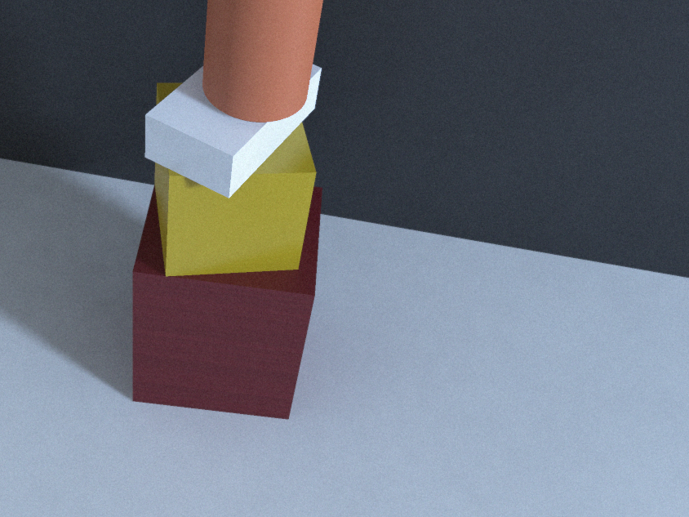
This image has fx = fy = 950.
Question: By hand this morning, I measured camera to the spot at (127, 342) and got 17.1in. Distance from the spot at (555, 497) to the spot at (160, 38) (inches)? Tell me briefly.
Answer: 10.8in

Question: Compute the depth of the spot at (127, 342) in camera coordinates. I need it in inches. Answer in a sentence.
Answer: No need to estimate: it's 17.1in.

